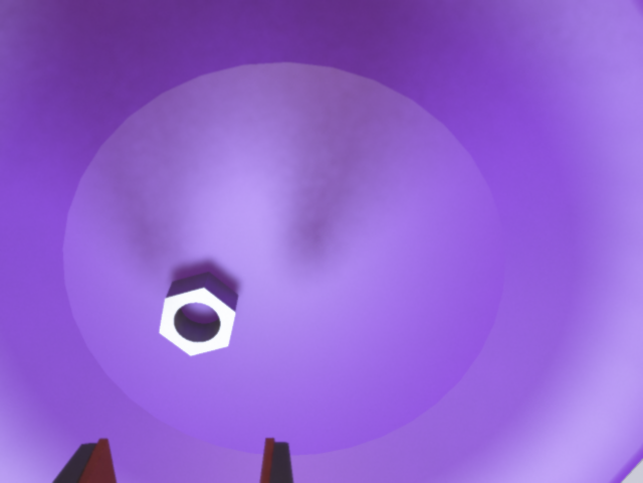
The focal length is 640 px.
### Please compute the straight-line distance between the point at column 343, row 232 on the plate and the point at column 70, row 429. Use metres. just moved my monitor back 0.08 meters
About 0.086 meters

